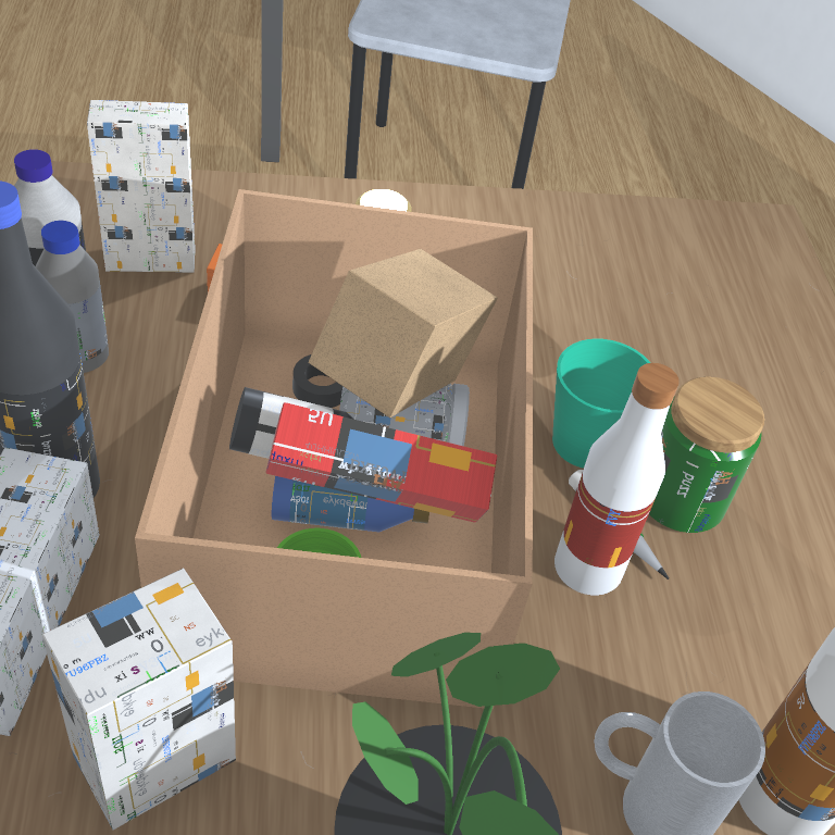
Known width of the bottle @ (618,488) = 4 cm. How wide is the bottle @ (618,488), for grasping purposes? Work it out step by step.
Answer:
True size ~ 4.0 cm (from the question)
Answer: 4.0 cm
